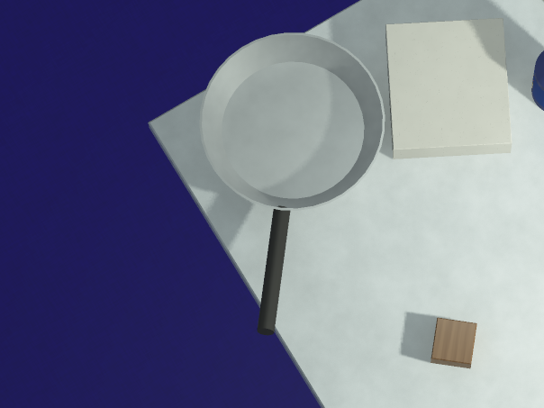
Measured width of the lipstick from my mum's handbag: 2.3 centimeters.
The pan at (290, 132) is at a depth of 435 centimeters.
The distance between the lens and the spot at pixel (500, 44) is 433 centimeters.
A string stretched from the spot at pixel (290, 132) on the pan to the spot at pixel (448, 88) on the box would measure 21 centimeters.
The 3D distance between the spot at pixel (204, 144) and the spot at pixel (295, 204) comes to 14 centimeters.
